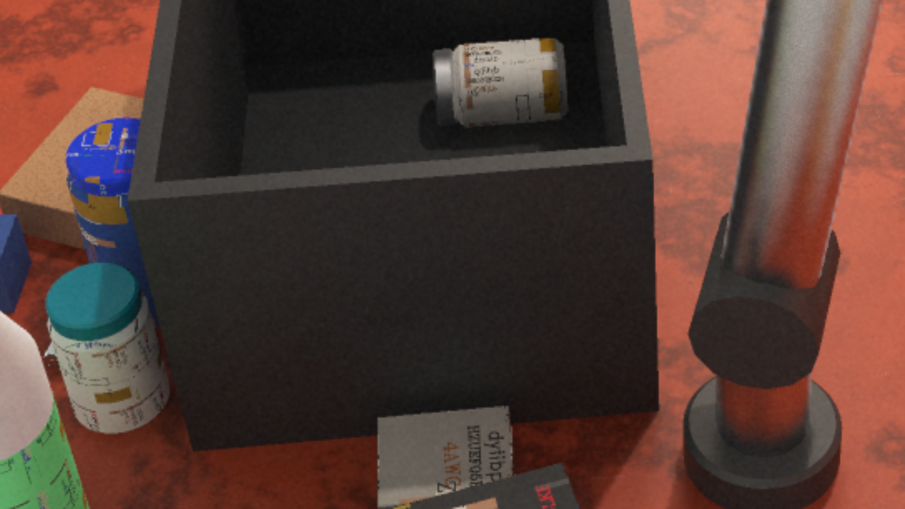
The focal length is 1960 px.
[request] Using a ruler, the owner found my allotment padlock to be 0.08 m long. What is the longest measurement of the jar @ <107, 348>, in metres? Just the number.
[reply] 0.11
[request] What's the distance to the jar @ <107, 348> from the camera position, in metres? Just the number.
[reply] 1.21
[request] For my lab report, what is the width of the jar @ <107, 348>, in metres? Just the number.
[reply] 0.06
